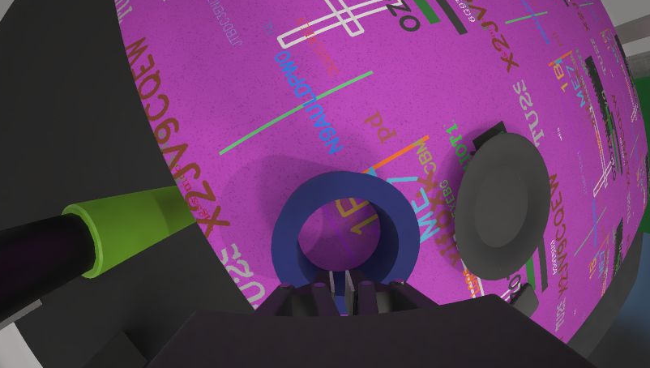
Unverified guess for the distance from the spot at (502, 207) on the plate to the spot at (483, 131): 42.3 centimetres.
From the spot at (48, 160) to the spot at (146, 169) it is 103.4 centimetres.
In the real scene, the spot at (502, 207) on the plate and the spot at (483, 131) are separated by 8.7 centimetres, point to point.
